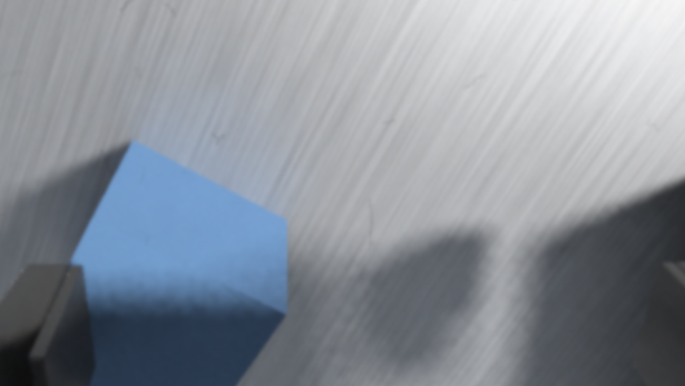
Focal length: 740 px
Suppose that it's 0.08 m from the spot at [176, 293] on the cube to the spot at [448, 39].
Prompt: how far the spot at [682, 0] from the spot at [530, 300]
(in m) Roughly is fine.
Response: 0.08

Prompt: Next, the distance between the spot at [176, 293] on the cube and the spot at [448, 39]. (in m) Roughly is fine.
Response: 0.08

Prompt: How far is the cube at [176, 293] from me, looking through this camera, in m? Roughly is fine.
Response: 0.14

